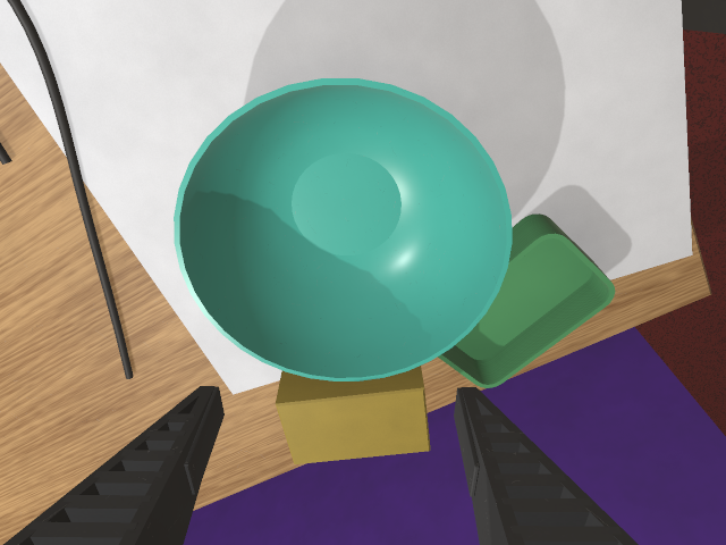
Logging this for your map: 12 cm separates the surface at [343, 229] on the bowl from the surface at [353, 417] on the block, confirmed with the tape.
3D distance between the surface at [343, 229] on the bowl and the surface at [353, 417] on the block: 12 cm
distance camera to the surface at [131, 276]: 34.2 cm
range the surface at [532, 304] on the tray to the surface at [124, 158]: 29.2 cm
